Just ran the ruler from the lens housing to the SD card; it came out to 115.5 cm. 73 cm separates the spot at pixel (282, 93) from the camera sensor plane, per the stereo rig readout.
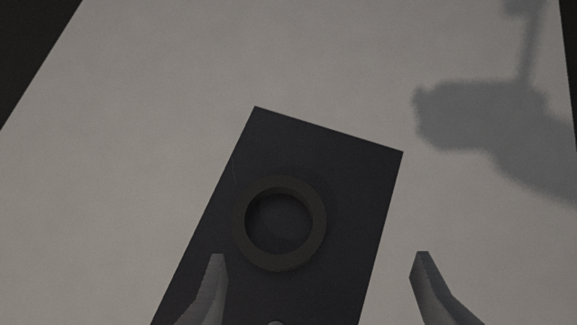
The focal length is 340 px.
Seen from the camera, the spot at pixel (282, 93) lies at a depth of 73 cm.
